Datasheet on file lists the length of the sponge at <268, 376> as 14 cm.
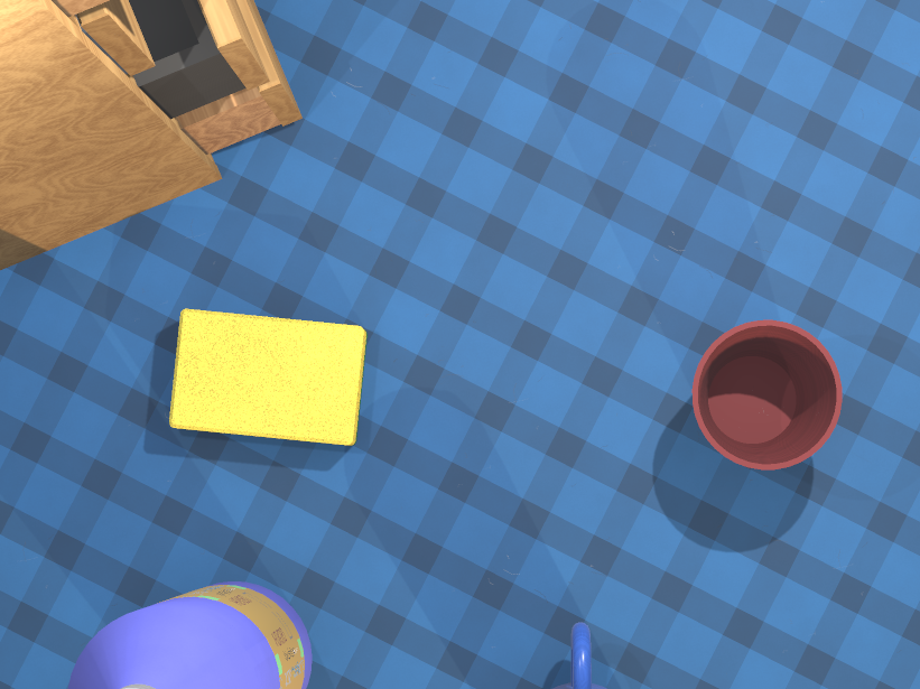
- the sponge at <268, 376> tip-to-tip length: 14 cm
